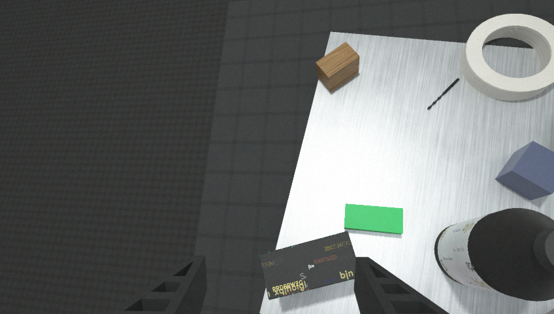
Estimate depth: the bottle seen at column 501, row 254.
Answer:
roughly 23.2 cm
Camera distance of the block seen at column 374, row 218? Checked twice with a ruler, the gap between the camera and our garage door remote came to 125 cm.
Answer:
roughly 37.6 cm
